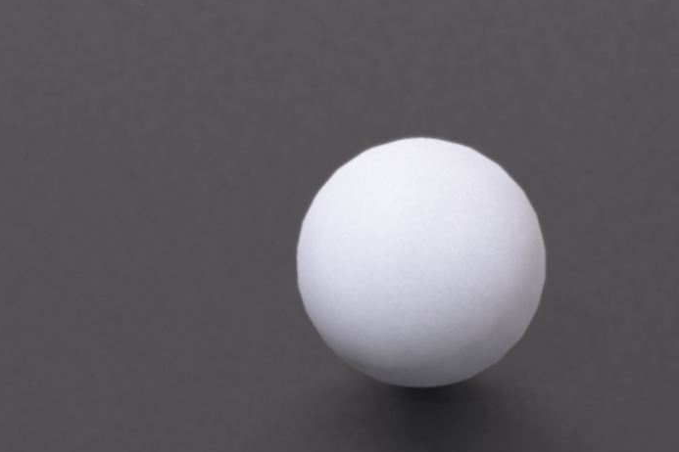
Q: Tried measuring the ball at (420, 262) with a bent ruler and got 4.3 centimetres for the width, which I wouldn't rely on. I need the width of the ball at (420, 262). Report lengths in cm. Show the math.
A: Distance from the camera ~ 48.0 cm
Opposite edges: (333, 175), (508, 350)
Apparent size = sqrt((508 - 333)**2 + (350 - 175)**2) = 247 px
Focal length ~ 2840 px
True size = distance from the camera * apparent size / focal length = 48.0 * 247 / 2840 = 4.2 cm
